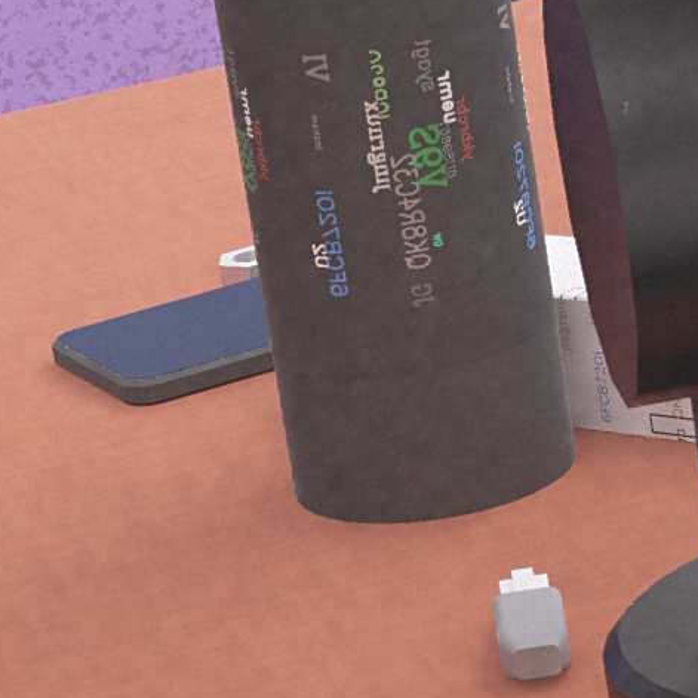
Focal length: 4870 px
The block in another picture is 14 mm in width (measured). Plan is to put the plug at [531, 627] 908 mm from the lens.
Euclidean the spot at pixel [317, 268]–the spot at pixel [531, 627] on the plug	143 mm
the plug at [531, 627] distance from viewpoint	1149 mm
